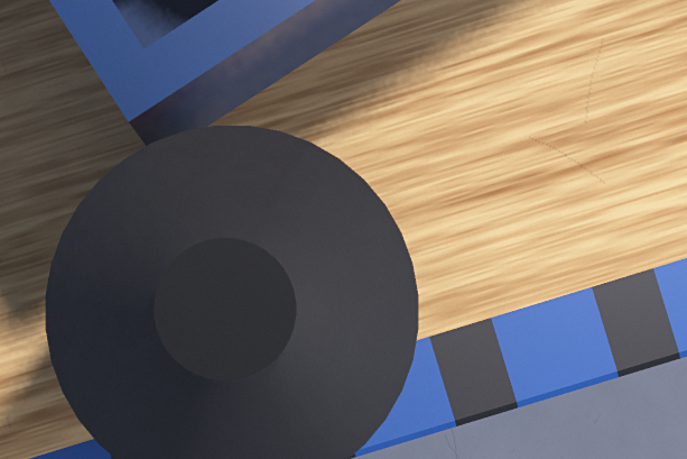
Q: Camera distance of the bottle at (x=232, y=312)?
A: 0.663 m
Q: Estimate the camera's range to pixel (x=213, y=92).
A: 0.877 m
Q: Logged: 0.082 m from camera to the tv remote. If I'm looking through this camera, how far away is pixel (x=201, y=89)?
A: 0.845 m
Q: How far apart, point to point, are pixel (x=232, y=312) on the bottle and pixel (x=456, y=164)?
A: 0.321 m
